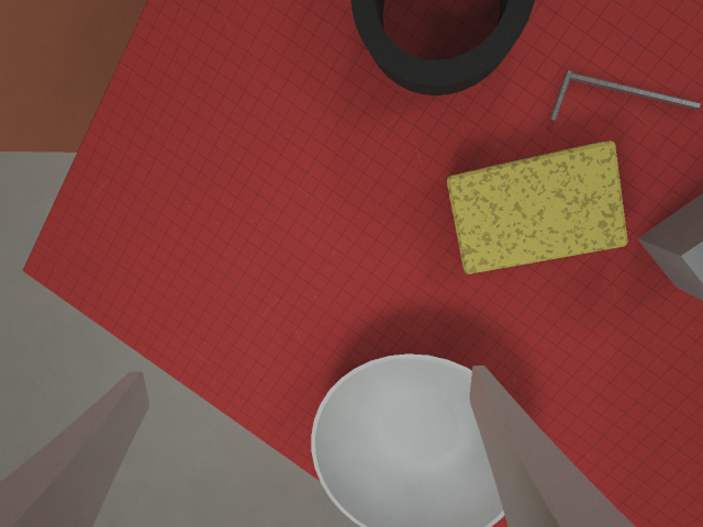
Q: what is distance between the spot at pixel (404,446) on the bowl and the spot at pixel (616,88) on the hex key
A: 11.7 inches.
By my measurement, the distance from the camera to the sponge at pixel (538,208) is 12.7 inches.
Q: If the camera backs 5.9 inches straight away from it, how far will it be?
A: 18.6 inches.
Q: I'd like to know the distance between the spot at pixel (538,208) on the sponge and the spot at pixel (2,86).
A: 24 inches.
